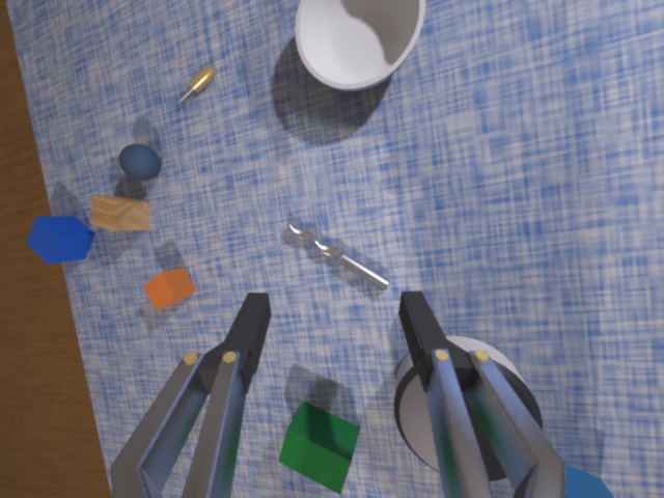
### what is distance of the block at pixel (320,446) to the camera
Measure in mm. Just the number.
204

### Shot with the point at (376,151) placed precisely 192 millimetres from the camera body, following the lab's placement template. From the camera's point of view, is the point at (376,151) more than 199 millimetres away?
Nope.

